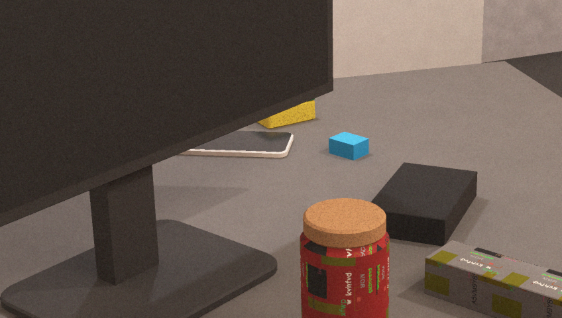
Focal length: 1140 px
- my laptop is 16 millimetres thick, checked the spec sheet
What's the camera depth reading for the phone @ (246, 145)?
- 1374 millimetres or so.
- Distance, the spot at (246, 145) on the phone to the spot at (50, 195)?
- approx 455 millimetres
